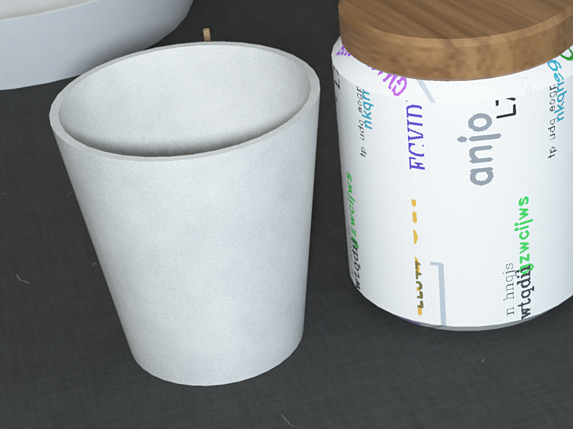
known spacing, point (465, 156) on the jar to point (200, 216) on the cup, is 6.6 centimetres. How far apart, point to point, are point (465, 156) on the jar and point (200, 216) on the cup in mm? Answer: 66
